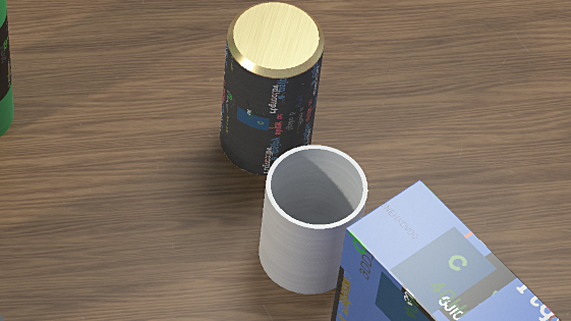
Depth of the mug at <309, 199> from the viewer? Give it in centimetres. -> I'd estimate 138.4 centimeters.
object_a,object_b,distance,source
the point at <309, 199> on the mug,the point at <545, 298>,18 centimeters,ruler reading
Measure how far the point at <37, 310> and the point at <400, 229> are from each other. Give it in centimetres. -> I get 30.9 centimeters.
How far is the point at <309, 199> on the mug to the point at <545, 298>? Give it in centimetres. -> It comes to 18 centimeters.
